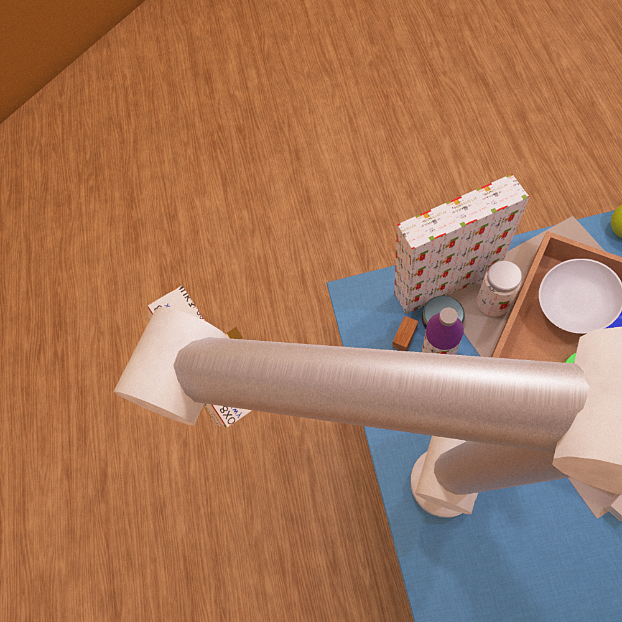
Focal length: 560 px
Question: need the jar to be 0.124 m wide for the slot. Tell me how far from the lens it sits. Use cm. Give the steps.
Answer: True size ~ 6.5 cm
Opposite edges: (483, 280), (514, 296)
Size in the image = sqrt((514 - 483)**2 + (296 - 280)**2) = 35 px
Distance from the camera = focal length * true size / size in the image = 560 * 6.5 / 35 = 104.0 cm
